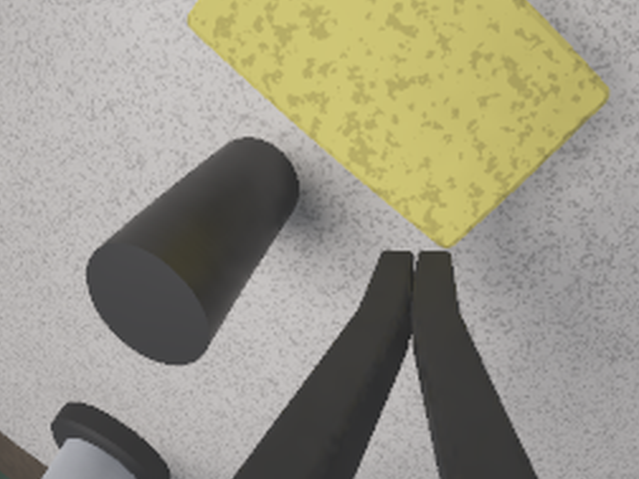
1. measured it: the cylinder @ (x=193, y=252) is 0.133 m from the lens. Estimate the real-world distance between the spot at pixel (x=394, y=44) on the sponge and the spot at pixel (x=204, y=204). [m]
Straight line: 0.077 m.
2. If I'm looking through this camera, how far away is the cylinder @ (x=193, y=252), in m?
You said it's 0.133 m.
